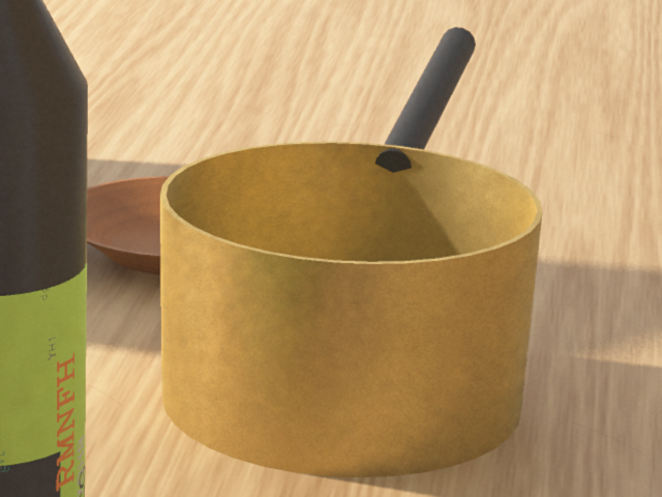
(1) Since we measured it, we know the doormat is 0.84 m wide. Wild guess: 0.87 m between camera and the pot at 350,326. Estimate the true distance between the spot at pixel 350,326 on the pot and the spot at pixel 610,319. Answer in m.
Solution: 0.3 m
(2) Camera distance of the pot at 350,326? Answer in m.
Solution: 1.11 m
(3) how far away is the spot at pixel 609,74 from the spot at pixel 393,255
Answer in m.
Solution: 0.64 m
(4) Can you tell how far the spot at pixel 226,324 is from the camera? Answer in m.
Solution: 1.14 m
